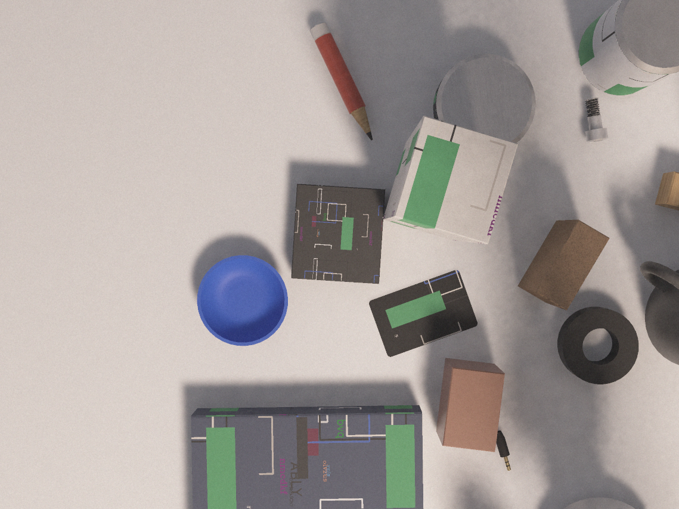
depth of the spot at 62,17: 75 centimeters.
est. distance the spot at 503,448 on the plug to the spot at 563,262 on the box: 18 centimeters.
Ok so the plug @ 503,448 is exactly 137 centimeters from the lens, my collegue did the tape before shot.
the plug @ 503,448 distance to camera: 137 centimeters.
